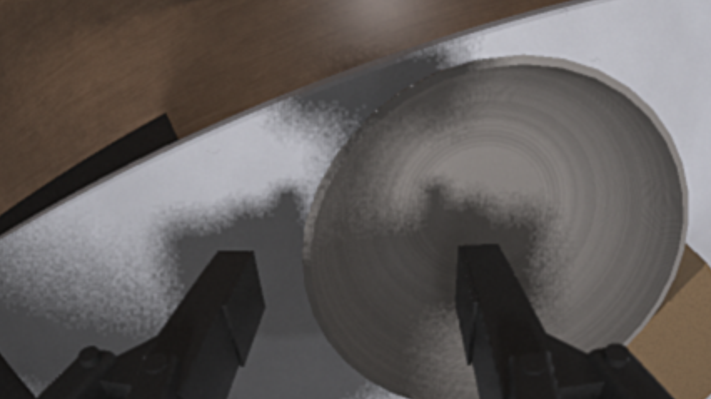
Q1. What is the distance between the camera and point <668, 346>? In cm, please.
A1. 21

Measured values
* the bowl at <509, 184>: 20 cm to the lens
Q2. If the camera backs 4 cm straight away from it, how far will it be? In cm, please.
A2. 24

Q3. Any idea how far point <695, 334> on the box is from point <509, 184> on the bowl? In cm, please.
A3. 16

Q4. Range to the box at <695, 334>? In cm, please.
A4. 21

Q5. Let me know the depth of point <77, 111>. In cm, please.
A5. 83

